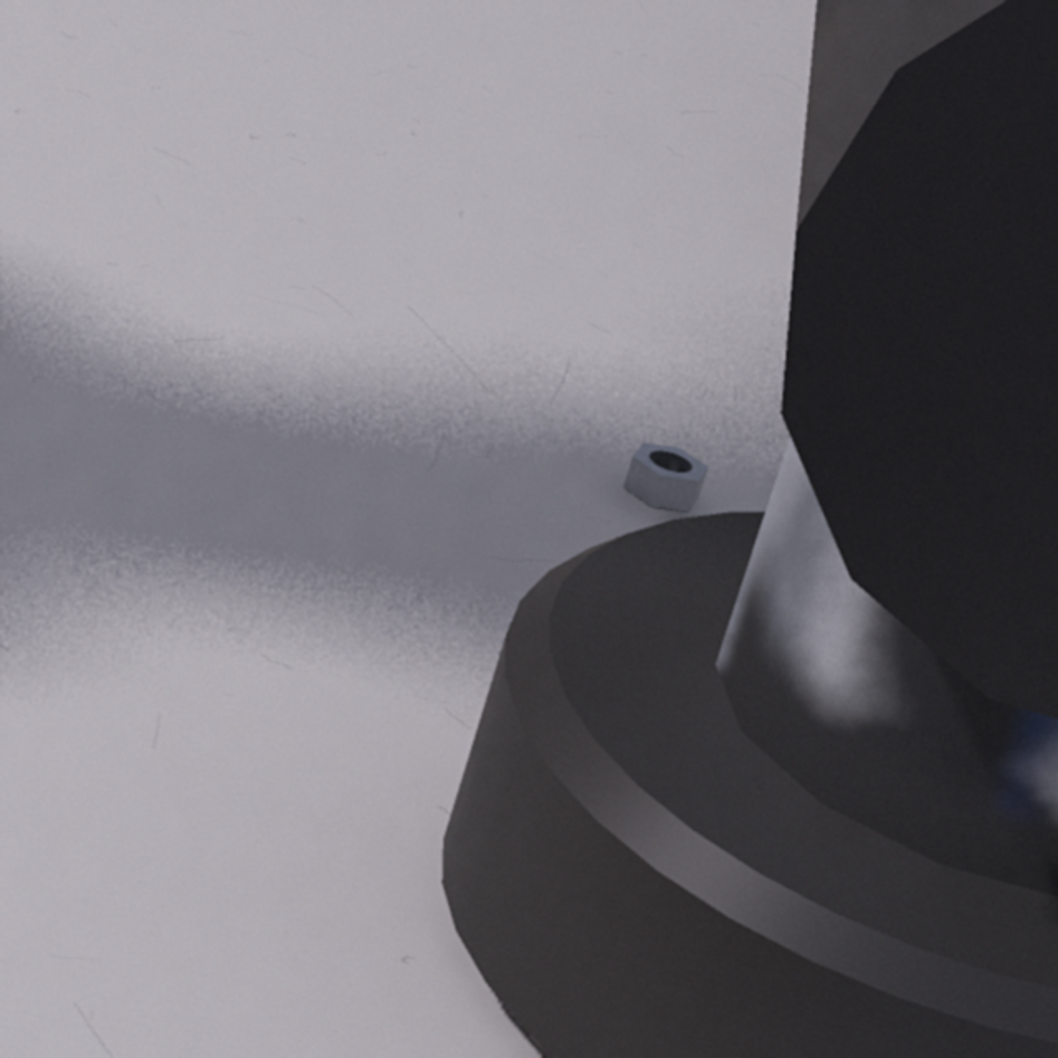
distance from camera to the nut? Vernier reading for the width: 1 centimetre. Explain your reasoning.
Real span ≈ 1.0 cm, as given
Opposite edges: (630, 465), (700, 489)
Span in pixels = √((700 - 630)² + (489 - 465)²) = 74 px
Focal length ≈ 4920 px
Distance = focal length · real span / span in pixels = 4920 · 1.0 / 74 = 66.5 cm
